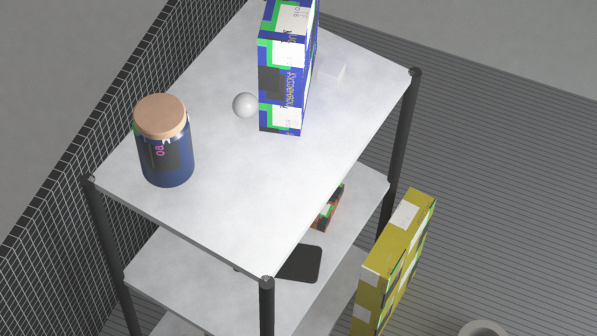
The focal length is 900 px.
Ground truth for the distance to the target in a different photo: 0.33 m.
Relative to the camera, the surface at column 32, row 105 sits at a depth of 3.28 m.
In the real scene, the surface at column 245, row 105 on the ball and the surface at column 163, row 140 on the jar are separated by 0.18 m, point to point.
